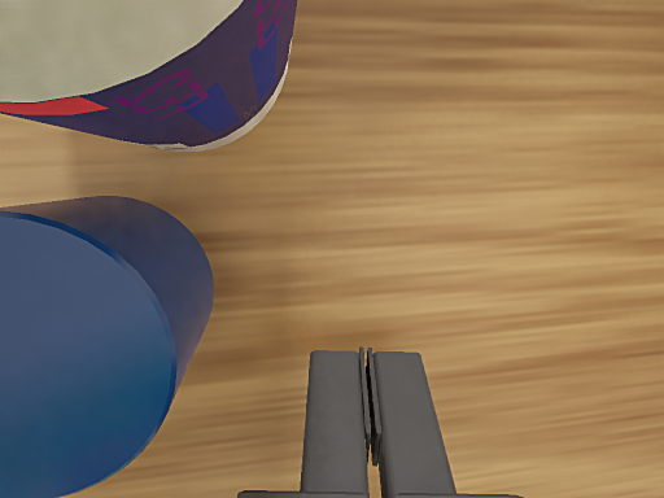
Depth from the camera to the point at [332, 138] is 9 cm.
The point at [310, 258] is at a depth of 9 cm.
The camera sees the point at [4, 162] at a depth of 8 cm.
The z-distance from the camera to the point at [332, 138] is 9 cm.
